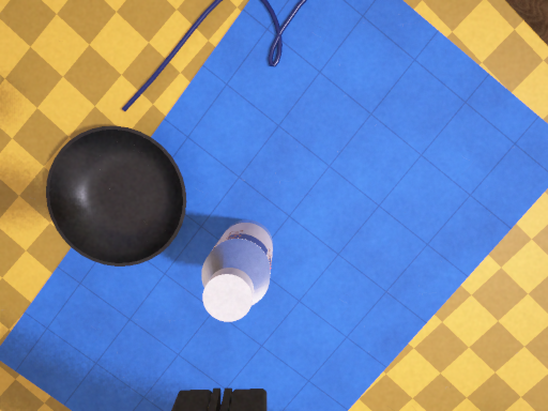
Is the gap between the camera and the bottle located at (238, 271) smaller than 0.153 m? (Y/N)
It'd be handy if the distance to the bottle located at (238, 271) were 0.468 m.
N.
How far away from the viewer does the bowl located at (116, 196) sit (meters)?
Roughly 0.351 m.
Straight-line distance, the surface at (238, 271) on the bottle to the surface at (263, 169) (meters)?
Roughly 0.137 m.
